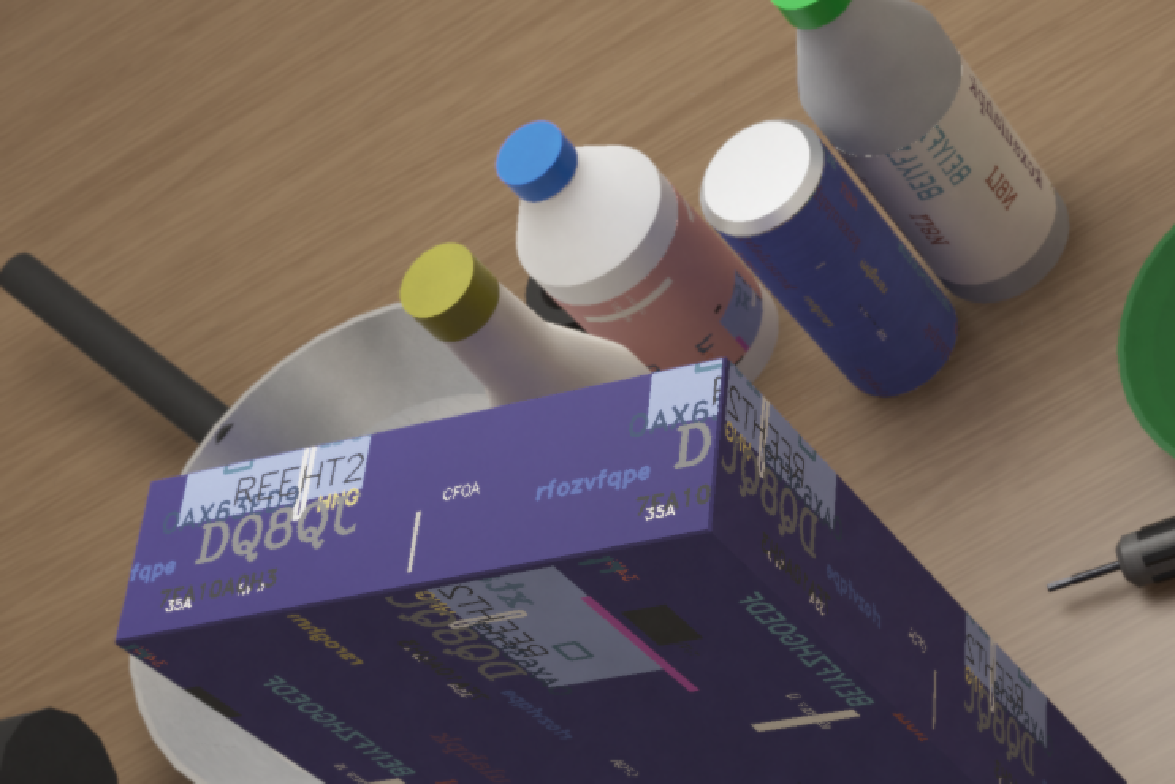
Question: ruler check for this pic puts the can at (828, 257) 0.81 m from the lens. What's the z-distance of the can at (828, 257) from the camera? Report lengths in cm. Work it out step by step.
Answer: Depth = 81.0 cm (from the question)
Answer: 81.0 cm
